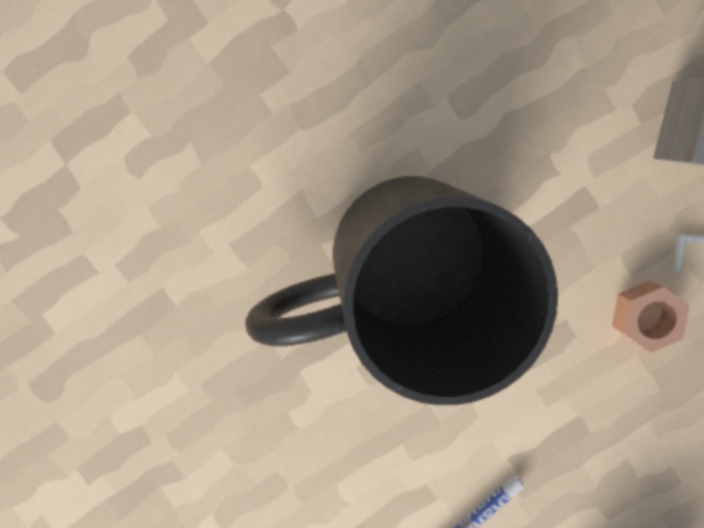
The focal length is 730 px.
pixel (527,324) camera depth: 10 in
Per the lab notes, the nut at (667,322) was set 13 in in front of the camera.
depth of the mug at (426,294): 13 in
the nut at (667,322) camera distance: 13 in
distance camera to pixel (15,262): 12 in
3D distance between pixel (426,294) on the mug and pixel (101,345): 6 in
